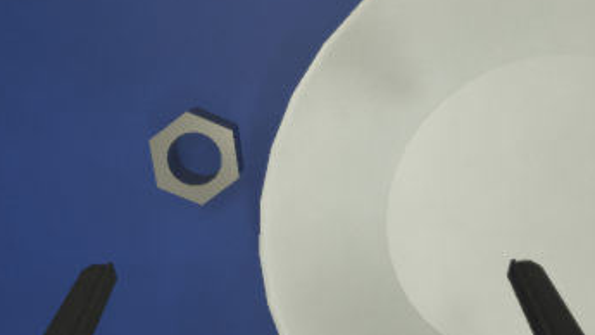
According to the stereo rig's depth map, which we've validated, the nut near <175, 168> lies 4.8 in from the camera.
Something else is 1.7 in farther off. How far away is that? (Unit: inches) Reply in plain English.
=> That would be 6.5 in.
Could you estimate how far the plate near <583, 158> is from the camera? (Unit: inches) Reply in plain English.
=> The depth is 4.8 in.
